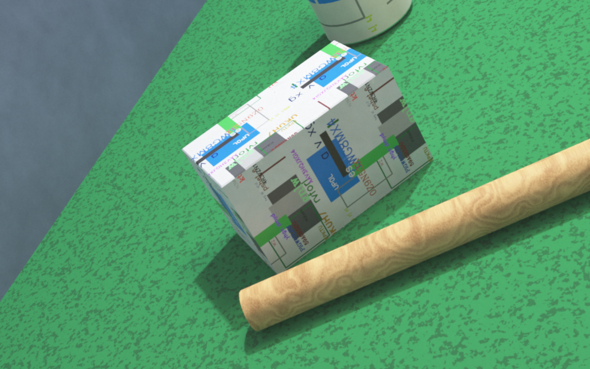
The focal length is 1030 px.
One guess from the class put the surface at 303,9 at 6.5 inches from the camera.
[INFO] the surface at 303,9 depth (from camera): 35.5 inches
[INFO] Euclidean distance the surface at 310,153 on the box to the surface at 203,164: 2.5 inches
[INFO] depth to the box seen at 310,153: 23.4 inches
